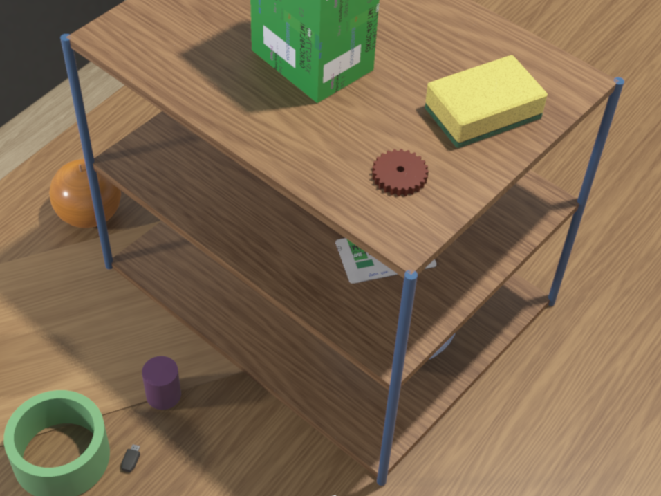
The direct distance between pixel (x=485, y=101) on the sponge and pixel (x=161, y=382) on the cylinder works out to 43.6 cm.
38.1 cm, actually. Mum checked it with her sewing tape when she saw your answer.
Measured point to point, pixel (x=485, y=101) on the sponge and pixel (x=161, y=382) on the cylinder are 38.1 cm apart.
